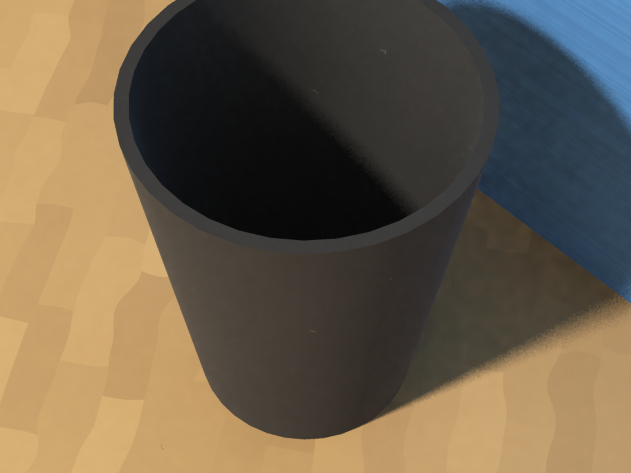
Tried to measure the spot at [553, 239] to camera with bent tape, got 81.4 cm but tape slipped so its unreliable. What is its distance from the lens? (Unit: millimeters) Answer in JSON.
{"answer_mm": 369}
